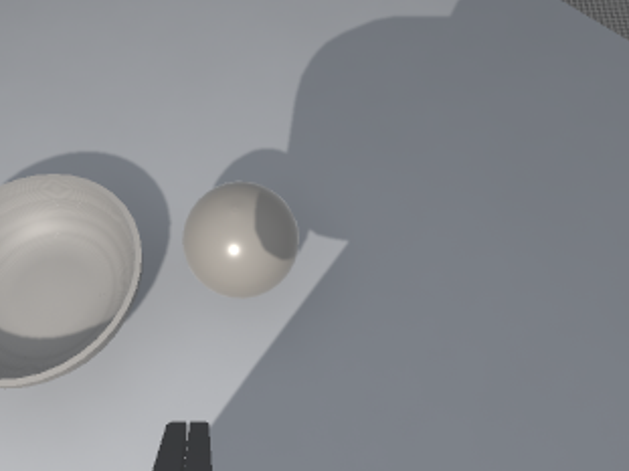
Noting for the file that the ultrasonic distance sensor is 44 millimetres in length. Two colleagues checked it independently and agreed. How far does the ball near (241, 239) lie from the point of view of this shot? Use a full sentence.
Measured from the camera, the ball near (241, 239) is 267 millimetres away.
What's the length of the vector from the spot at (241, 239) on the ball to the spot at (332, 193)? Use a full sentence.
Measured in 3D, the distance from the spot at (241, 239) on the ball to the spot at (332, 193) is 90 millimetres.
